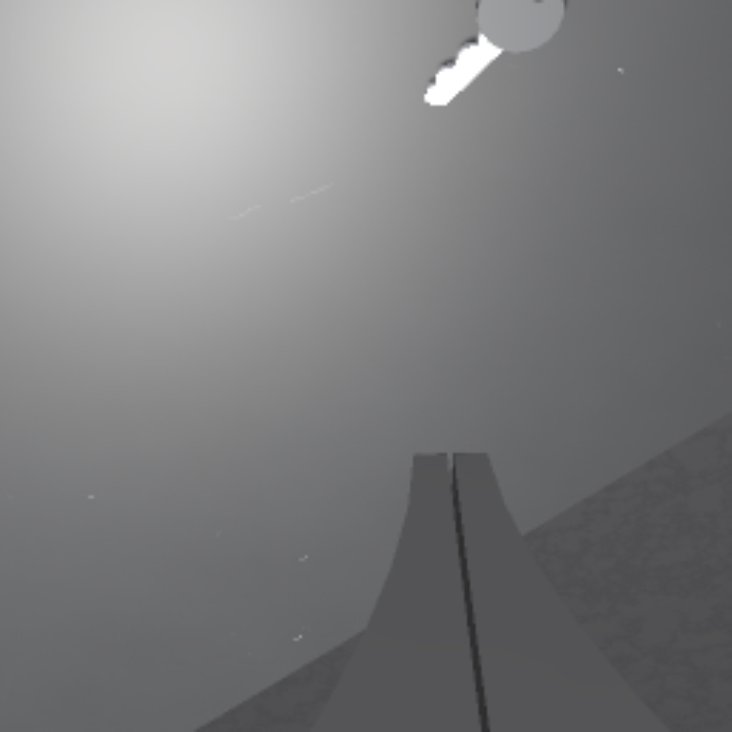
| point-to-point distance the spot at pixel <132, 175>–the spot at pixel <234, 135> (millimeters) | 33 |
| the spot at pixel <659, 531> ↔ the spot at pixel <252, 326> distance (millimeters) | 1685 |
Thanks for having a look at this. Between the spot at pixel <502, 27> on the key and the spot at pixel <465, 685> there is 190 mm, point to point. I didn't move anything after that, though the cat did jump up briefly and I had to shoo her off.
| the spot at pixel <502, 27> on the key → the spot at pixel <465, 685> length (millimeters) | 190 |
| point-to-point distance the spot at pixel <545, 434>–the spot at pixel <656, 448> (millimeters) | 43 |
